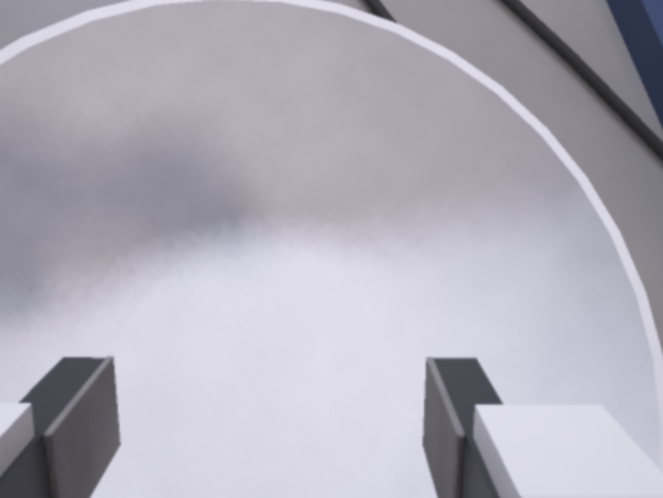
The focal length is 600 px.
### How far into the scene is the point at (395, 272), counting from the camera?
That's 184mm.

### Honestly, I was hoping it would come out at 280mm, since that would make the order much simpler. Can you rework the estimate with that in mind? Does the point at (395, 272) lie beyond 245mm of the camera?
Nope.

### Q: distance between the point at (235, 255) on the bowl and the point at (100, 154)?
It's about 47mm.

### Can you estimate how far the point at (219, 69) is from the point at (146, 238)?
It's about 52mm.

